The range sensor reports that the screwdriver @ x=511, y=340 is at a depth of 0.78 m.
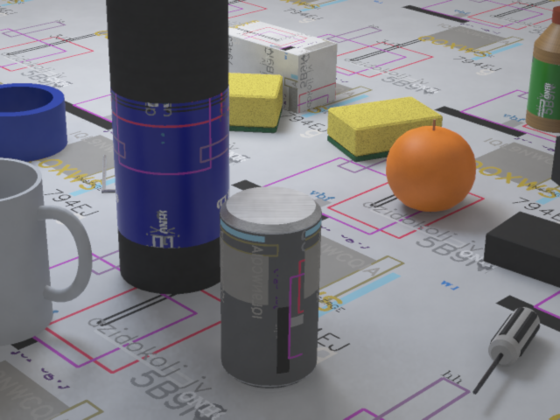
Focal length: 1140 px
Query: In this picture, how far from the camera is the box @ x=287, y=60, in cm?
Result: 121.9 centimeters
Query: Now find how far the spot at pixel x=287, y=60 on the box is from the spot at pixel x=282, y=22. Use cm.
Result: 35.1 centimeters
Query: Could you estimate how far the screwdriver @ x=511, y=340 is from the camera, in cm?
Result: 78 centimeters
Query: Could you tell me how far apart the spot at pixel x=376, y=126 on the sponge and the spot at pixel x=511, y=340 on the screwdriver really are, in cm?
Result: 37.5 centimeters
